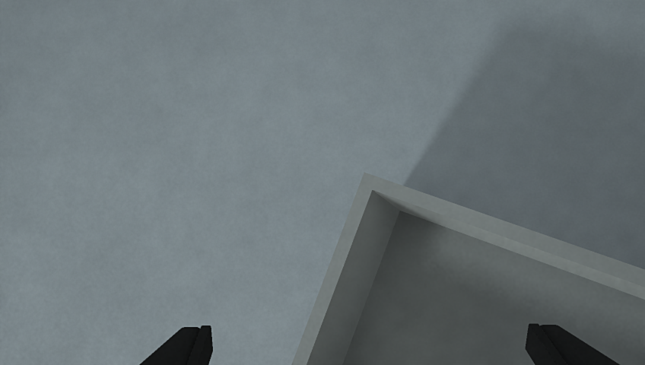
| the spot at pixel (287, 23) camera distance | 274mm |
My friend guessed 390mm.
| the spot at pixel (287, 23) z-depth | 274mm |
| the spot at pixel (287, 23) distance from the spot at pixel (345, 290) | 155mm |
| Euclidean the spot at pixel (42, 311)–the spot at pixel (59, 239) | 41mm |
